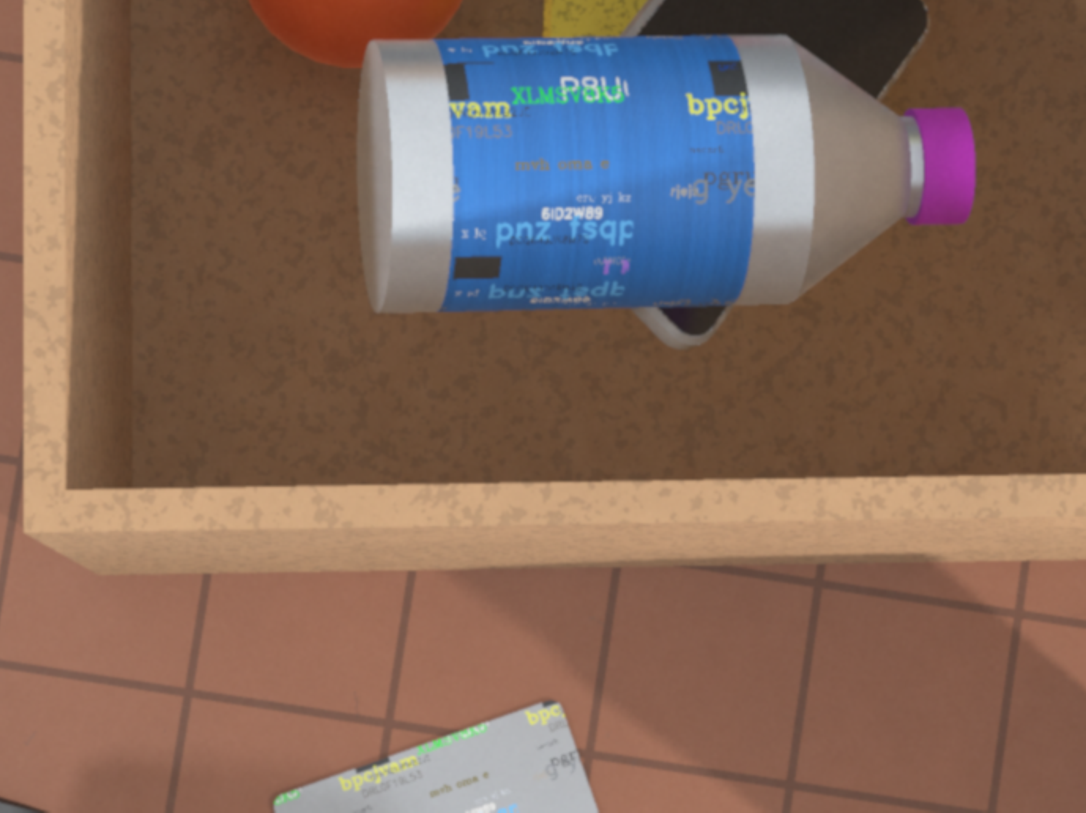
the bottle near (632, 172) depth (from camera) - 1162 mm.
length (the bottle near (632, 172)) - 157 mm.
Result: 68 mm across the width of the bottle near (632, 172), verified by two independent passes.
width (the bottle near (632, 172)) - 68 mm.
